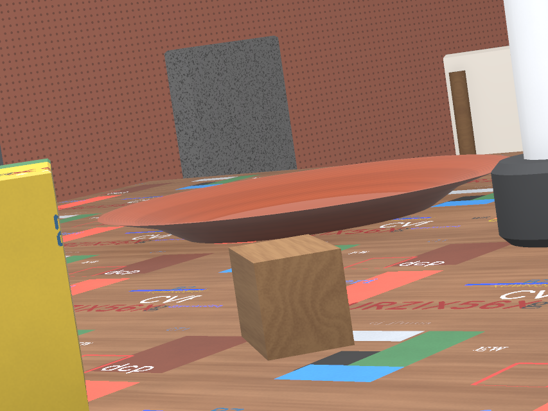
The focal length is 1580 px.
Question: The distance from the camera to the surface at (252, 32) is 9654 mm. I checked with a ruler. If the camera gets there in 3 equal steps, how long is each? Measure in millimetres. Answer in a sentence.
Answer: Going by the figure you gave, it's 3218 mm.

